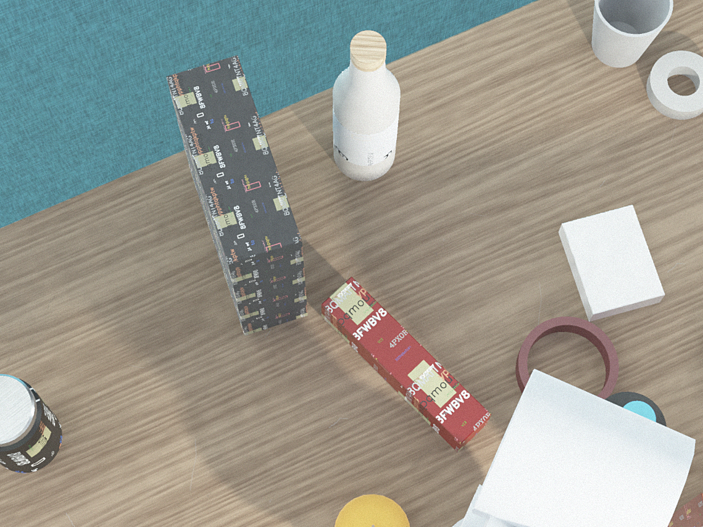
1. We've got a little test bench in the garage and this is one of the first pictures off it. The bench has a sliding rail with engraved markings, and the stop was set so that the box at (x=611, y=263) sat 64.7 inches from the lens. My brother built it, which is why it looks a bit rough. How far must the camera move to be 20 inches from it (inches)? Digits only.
44.7
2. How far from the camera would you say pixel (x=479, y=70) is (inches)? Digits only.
68.8
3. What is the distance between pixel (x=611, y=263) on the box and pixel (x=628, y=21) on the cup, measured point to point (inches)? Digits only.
11.9
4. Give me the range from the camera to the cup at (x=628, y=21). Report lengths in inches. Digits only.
69.2
